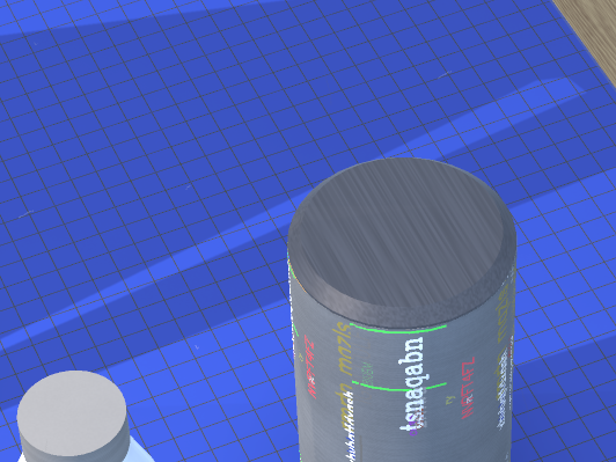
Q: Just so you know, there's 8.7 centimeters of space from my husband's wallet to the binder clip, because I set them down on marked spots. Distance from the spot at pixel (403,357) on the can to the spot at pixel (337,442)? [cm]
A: 5.2 centimeters.
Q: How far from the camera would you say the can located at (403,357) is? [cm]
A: 80.2 centimeters.
